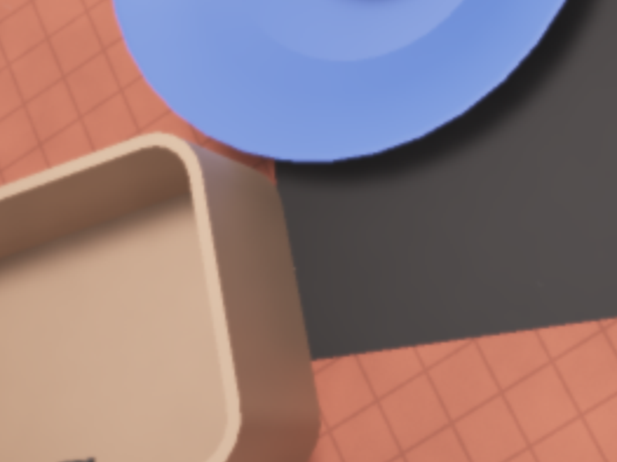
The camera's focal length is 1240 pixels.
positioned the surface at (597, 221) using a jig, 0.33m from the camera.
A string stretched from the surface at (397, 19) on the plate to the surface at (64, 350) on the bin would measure 0.14m.
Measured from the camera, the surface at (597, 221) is 0.33m away.
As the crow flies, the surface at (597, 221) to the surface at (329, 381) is 0.09m.
